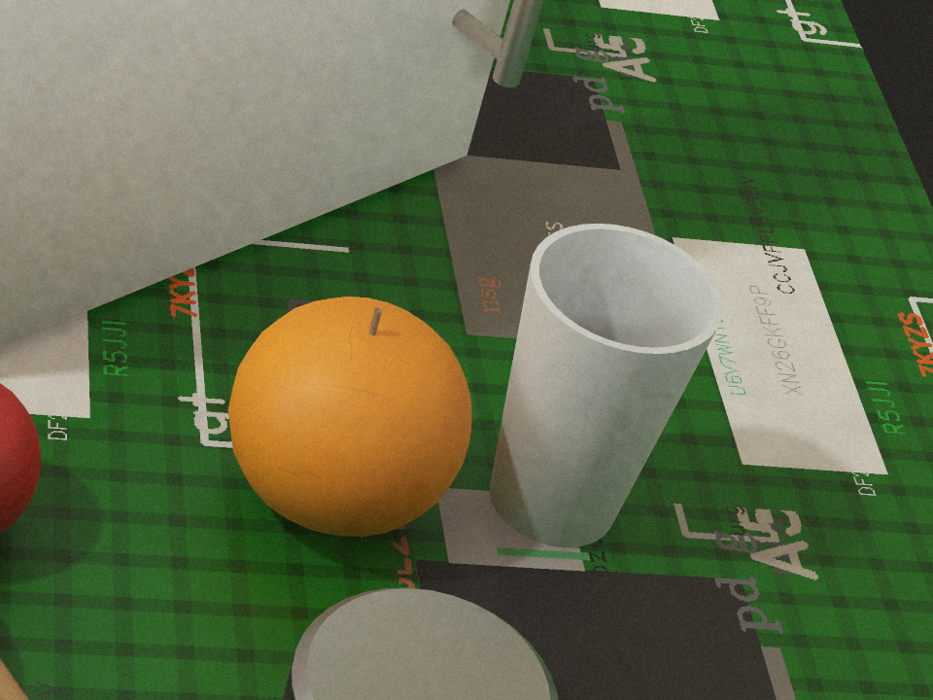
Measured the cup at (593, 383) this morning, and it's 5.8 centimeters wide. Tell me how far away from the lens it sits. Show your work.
Real size = 5.8 cm, as given
Opposite edges: (515, 345), (665, 425)
Size in the image = √((665 - 515)² + (425 - 345)²) = 170 px
Focal length ≈ 2390 px
Depth = focal length × real size / size in the image = 2390 × 5.8 / 170 = 81.5 cm
